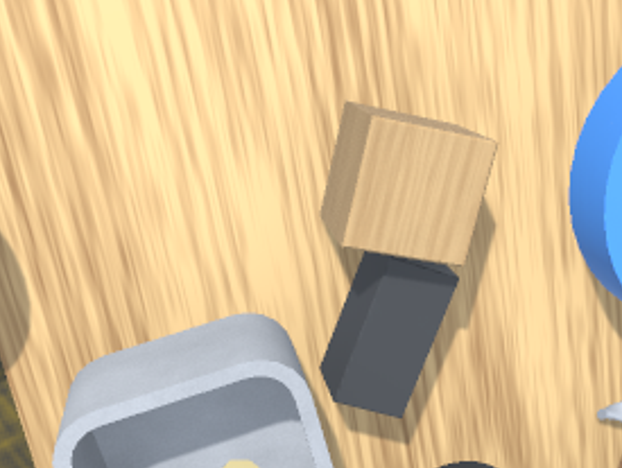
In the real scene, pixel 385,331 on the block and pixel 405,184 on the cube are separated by 0.05 meters, point to point.
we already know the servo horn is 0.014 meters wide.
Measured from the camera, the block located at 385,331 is 0.246 meters away.
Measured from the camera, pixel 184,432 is 0.269 meters away.
